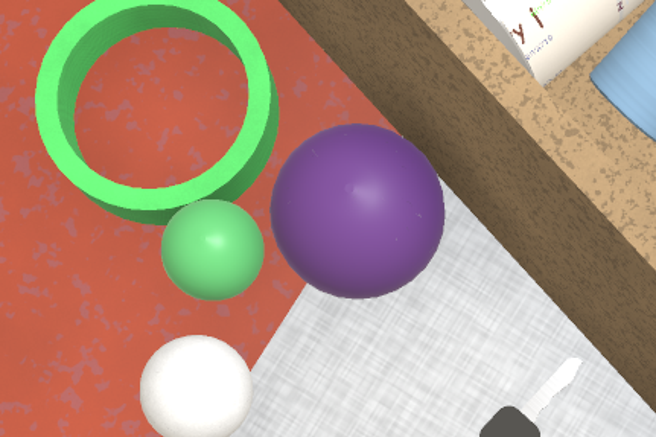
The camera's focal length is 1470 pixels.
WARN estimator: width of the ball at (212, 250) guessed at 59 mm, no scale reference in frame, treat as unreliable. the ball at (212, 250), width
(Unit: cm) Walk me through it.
Depth ~ 56.4 cm
Opposite edges: (176, 213), (248, 285)
Size in pixels = sqrt((248 - 176)**2 + (285 - 213)**2) = 102 px
Actual size = depth * size in pixels / focal length = 56.4 * 102 / 1470 = 3.9 cm
